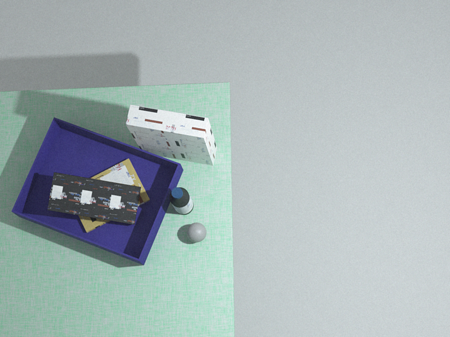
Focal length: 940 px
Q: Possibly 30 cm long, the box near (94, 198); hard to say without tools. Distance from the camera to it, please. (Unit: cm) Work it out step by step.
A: Physical span ≈ 24.9 cm
Endpoints: (50, 191), (137, 205)
Span in the image = √((137 − 50)² + (205 − 191)²) = 88 px
Distance from the camera = focal length × physical span ÷ span in the image = 940 × 24.9 ÷ 88 = 266.0 cm
